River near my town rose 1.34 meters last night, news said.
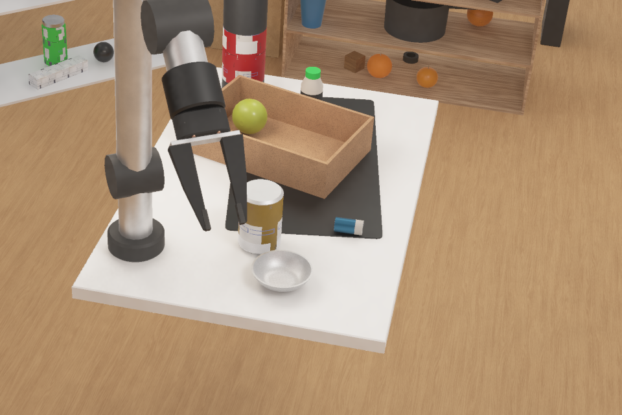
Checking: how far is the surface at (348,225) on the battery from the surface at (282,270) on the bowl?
I'd say 0.16 meters.

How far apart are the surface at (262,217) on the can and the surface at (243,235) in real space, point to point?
Around 0.06 meters.

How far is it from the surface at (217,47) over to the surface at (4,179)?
About 0.98 meters apart.

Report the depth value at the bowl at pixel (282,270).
Its depth is about 1.99 meters.

